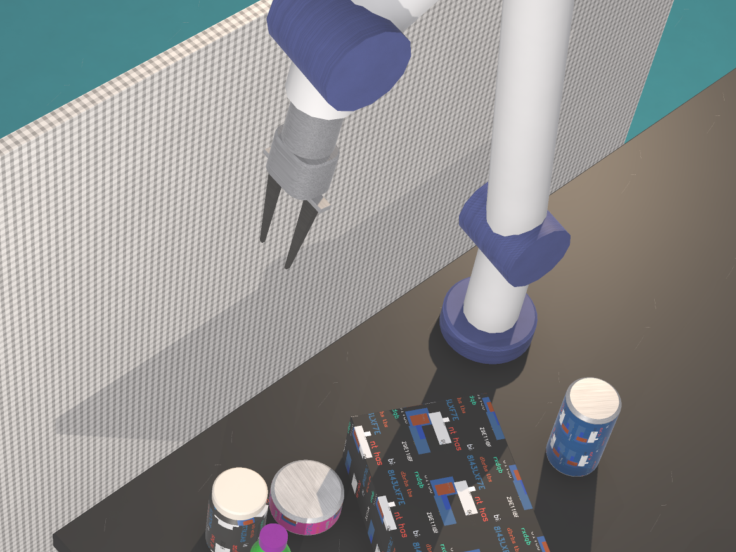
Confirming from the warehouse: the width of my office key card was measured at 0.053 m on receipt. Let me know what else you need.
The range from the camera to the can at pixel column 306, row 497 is 2 m.
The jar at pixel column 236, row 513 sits 1.89 m from the camera.
